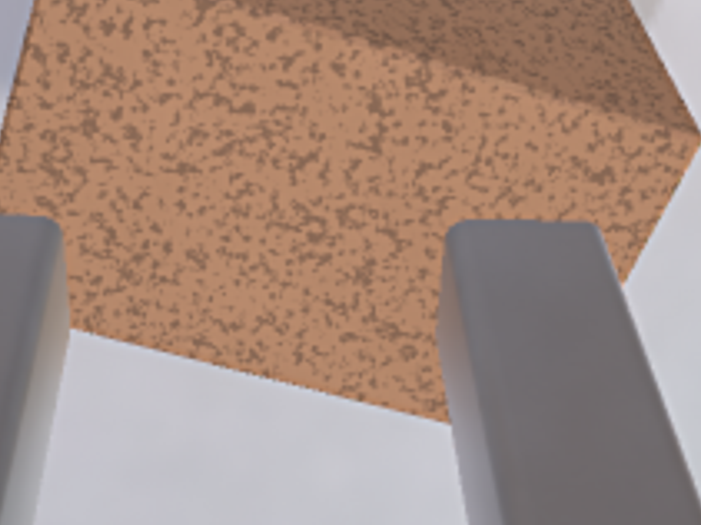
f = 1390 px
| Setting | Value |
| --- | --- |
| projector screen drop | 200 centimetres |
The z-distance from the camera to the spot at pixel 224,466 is 30 centimetres.
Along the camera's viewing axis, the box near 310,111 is 18 centimetres out.
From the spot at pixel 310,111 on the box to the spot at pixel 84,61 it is 3 centimetres.
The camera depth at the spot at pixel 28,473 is 11 centimetres.
